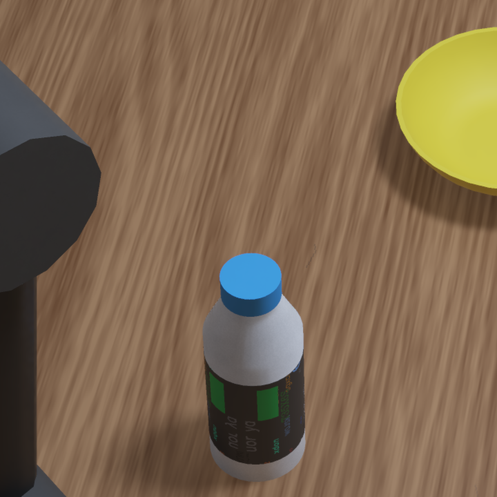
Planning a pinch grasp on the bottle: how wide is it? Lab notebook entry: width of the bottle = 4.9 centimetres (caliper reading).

The span of the bottle from edge to edge is 4.9 centimetres.

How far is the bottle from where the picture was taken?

The z-distance from the camera to the bottle is 119.6 centimetres.

